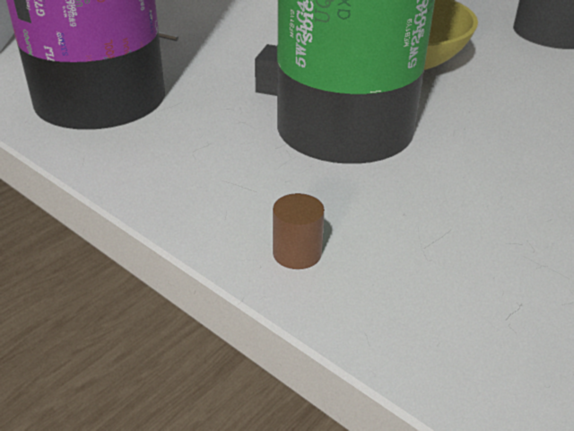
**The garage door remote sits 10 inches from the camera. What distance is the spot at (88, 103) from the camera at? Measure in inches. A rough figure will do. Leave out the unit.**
14

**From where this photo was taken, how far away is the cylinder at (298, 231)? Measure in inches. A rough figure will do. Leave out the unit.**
10

